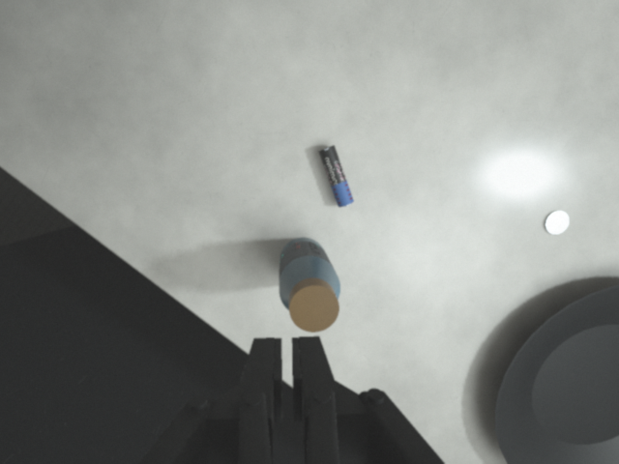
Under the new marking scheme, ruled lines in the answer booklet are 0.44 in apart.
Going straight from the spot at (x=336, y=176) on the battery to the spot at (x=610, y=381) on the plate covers 14 in.
